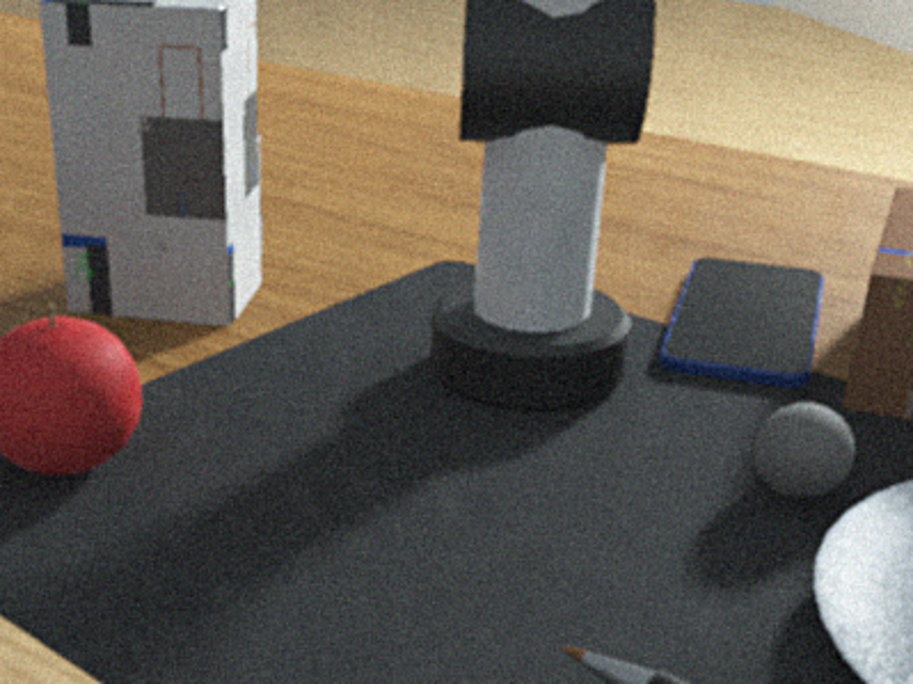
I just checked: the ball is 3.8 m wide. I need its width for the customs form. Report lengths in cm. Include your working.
3.8 m can't be right, so I'll go by the picture.
Depth ≈ 60.6 cm
Edge pixels: (756, 450), (852, 450)
Size in pixels = 852 - 756 = 96 px
Focal length ≈ 1430 px
Real size = depth * size in pixels / focal length = 60.6 * 96 / 1430 = 4.1 cm
